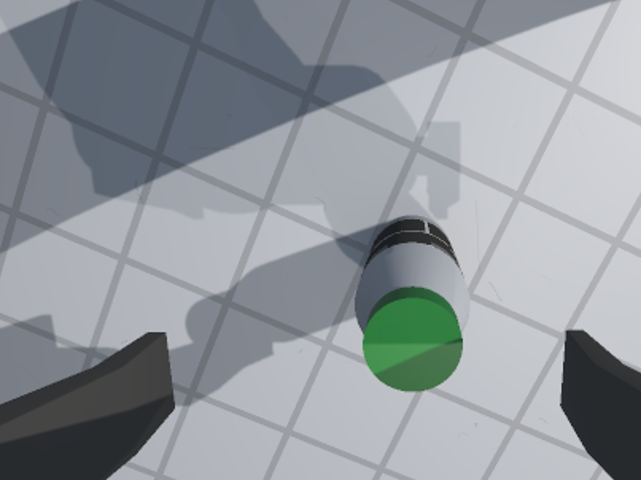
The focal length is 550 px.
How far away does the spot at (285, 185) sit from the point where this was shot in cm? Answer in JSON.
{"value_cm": 29.4}

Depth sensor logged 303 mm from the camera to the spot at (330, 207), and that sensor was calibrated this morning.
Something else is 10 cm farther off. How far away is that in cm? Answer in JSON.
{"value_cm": 40.3}

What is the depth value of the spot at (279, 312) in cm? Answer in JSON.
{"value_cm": 31.8}

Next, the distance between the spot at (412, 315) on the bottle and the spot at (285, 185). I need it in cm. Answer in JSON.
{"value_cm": 15.8}

